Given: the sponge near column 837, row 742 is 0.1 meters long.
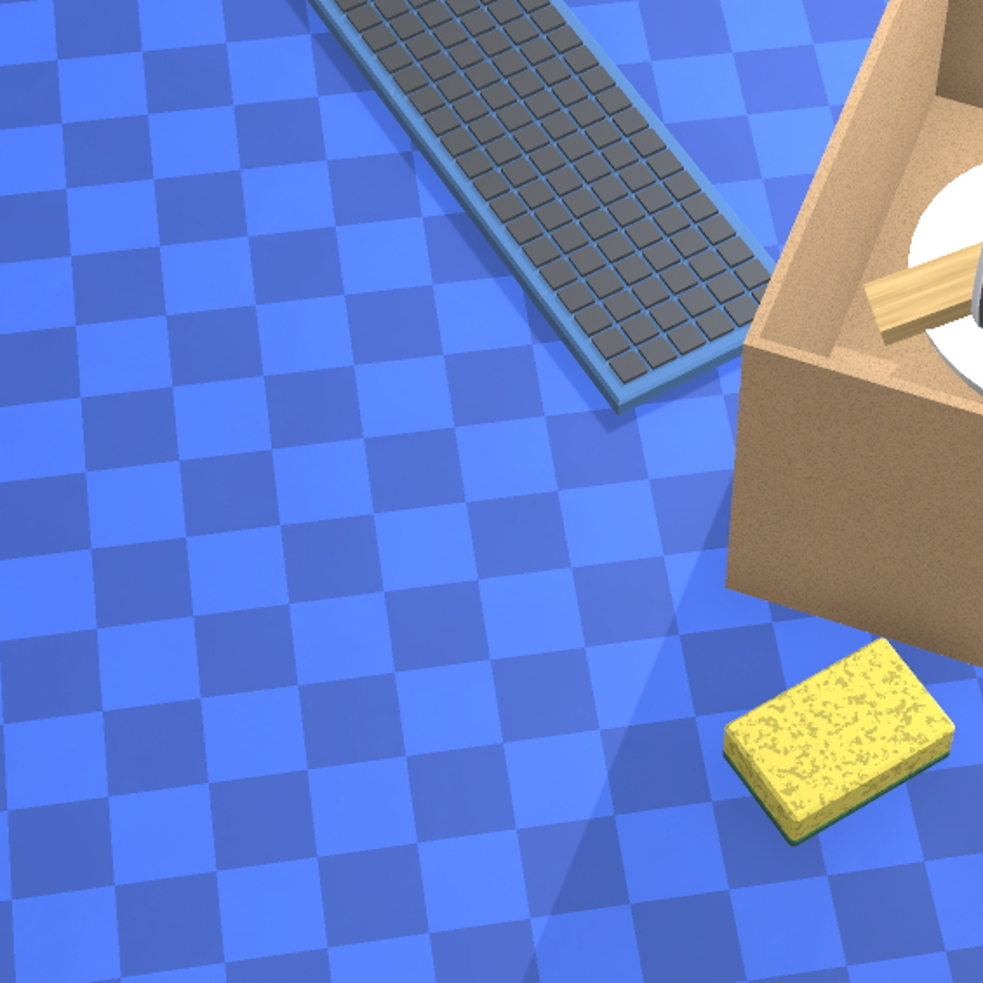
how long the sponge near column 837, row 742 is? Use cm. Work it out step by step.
Real size ≈ 10.0 cm (given)
No estimate is needed, so the answer is 10.0 cm.
